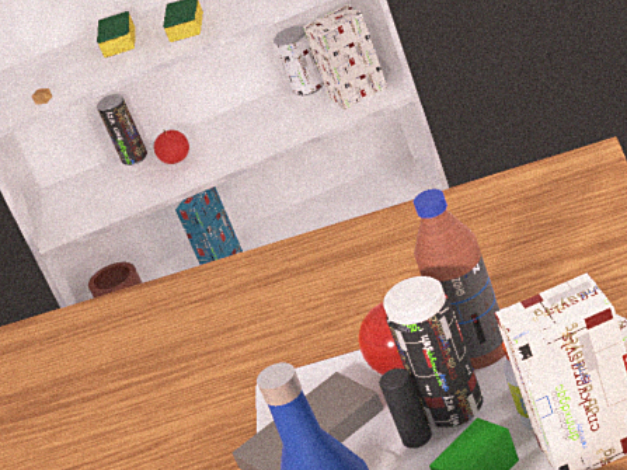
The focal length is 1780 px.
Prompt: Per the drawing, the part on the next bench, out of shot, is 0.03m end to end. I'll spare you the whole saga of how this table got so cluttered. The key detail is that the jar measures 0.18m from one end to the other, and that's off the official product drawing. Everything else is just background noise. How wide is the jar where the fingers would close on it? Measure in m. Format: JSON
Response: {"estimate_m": 0.07}

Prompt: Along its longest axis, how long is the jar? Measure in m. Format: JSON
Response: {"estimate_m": 0.18}

